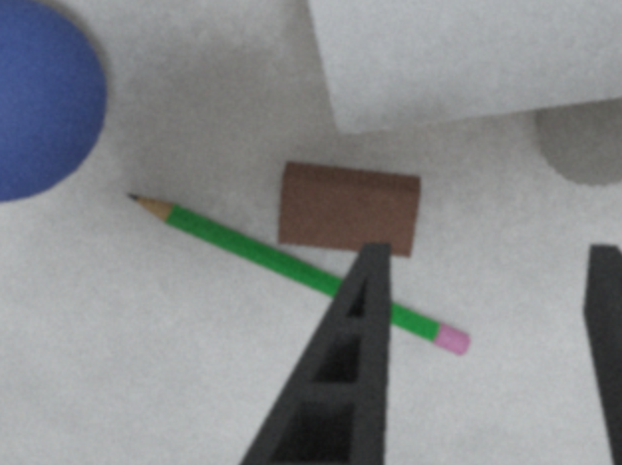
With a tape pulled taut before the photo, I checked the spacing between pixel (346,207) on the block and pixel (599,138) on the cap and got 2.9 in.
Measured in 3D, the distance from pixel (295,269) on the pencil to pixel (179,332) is 2 in.
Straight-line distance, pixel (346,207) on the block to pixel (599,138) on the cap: 2.9 in.
